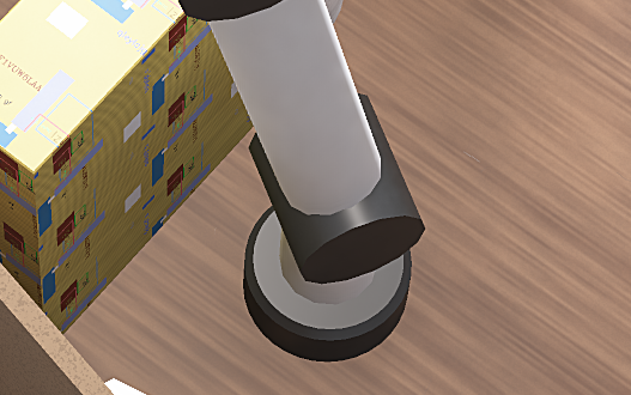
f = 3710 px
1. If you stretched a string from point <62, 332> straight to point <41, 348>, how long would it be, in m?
~0.23 m
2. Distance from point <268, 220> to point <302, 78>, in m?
~0.26 m
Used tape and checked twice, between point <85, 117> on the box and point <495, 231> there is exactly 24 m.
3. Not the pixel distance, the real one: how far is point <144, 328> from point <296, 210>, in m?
~0.15 m
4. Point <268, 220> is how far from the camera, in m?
~1.75 m
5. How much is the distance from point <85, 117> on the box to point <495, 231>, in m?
24 m can't be right. It looks like about 0.28 m.
